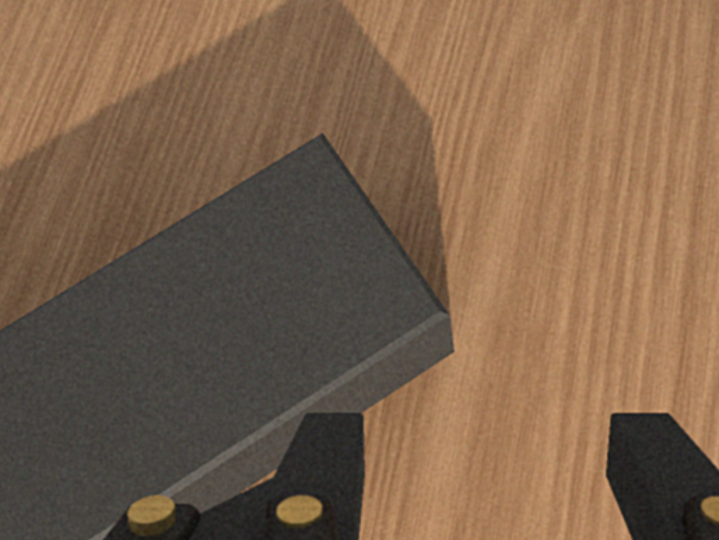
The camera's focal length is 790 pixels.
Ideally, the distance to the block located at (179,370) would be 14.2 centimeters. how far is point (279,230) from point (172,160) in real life about 7.1 centimeters
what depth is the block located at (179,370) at about 17.4 centimeters
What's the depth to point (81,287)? about 18.4 centimeters
